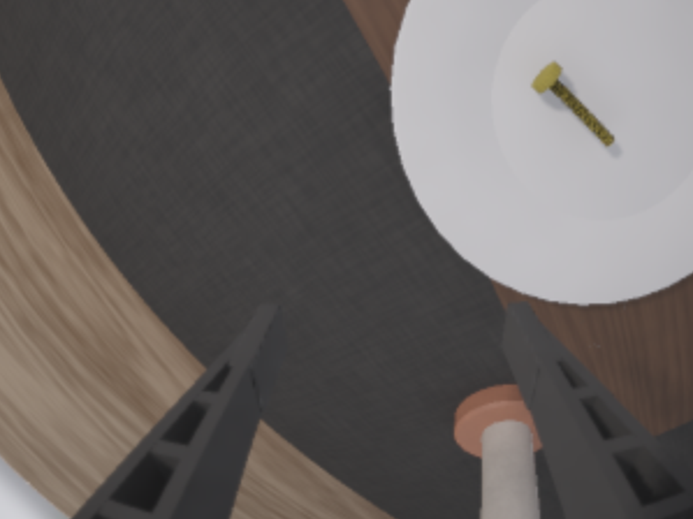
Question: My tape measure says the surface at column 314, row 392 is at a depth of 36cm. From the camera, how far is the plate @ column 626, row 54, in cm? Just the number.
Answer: 16.1

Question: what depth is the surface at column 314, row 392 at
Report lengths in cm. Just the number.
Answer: 36

